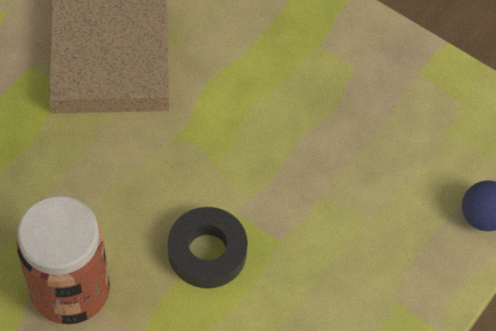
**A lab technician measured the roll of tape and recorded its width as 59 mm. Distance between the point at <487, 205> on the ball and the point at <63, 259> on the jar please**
Around 319 mm.

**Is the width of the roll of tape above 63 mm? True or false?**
False.

